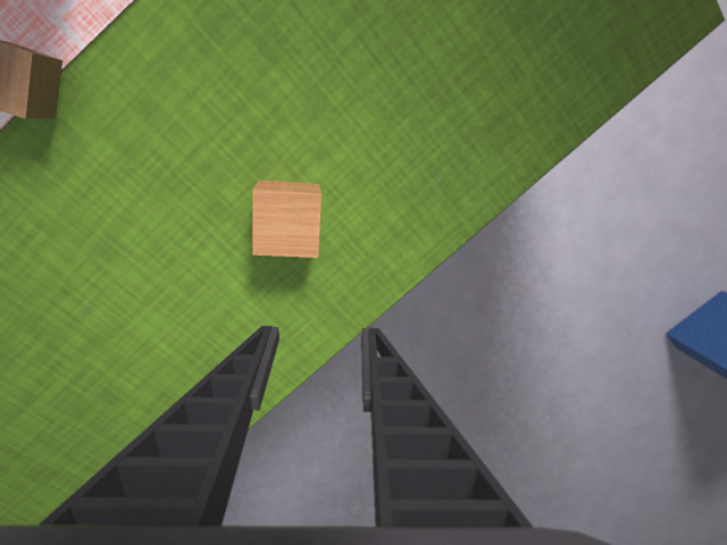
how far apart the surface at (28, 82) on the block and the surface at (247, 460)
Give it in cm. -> 113.8 cm
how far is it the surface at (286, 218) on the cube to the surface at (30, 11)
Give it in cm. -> 17 cm
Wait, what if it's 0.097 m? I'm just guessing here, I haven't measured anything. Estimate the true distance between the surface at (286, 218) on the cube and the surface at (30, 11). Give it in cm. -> 17 cm
